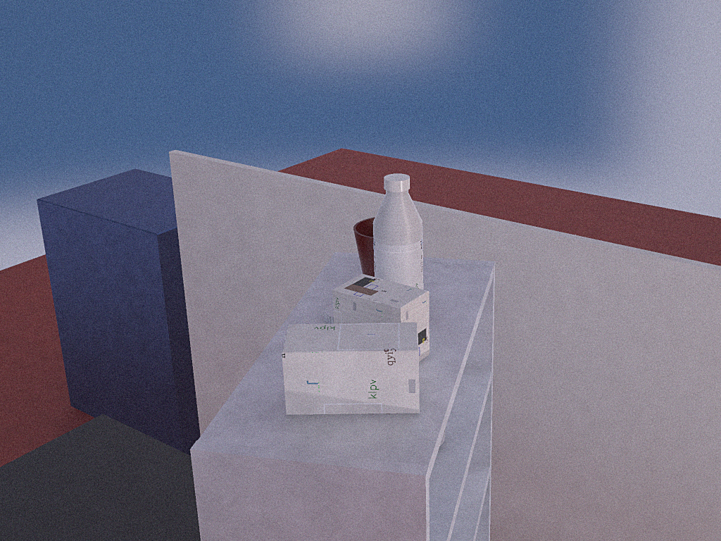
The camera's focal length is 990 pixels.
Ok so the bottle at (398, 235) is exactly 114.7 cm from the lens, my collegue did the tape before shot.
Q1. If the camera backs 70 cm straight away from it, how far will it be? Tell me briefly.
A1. Going by the figure you gave, it's 184.7 cm.

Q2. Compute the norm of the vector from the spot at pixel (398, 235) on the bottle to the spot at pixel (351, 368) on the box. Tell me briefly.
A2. It comes to 21.3 cm.

